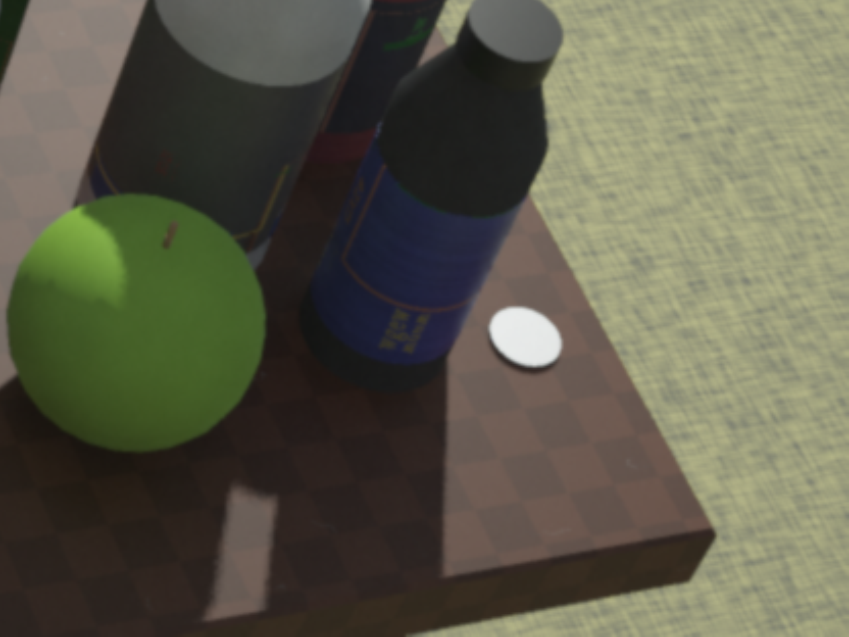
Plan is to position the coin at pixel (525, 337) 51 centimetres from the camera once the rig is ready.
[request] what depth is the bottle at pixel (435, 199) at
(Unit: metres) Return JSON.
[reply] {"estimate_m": 1.21}
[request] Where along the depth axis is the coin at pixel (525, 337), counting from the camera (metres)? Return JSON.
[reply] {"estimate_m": 1.3}
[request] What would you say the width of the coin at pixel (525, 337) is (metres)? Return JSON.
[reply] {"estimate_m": 0.02}
